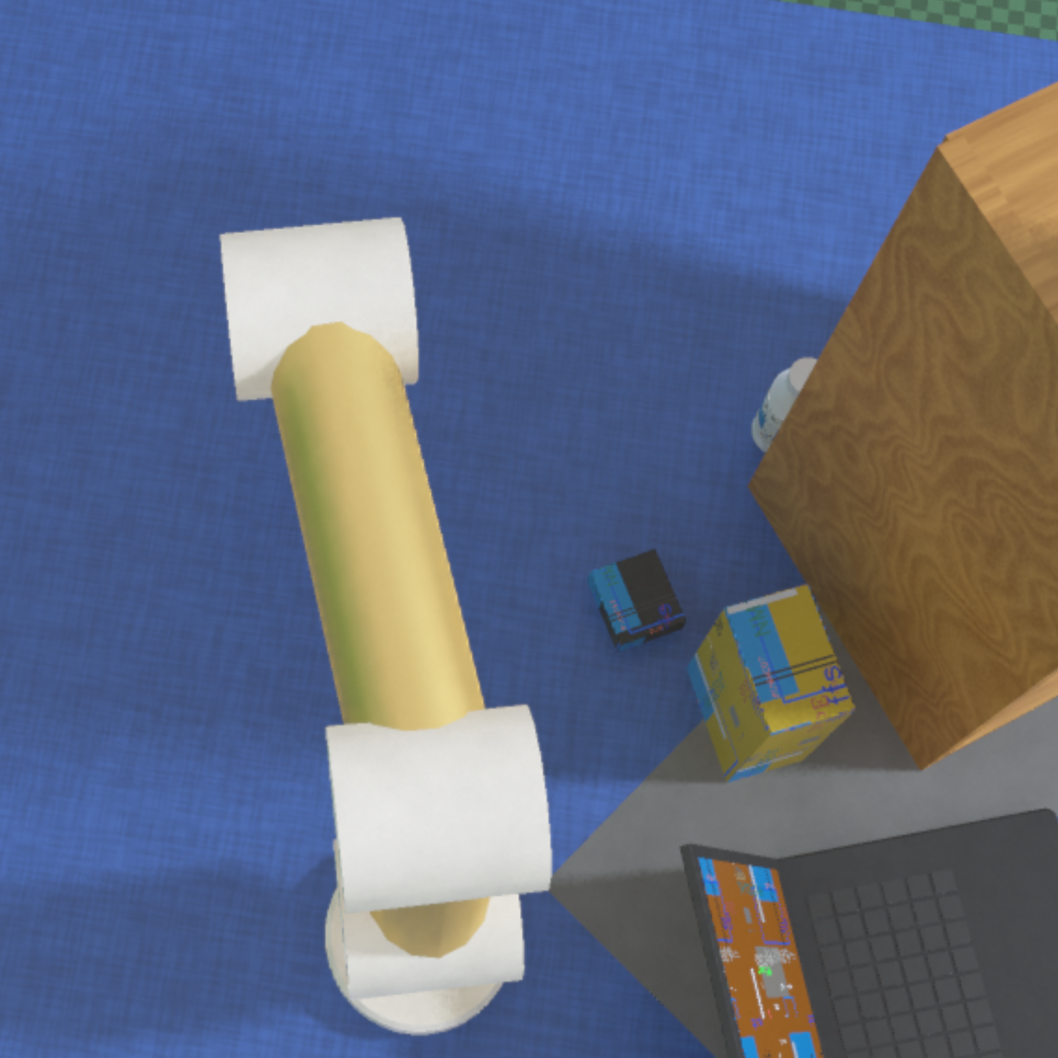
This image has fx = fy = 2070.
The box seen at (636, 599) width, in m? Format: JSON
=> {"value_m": 0.06}
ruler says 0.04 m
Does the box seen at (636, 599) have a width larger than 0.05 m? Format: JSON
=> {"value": false}
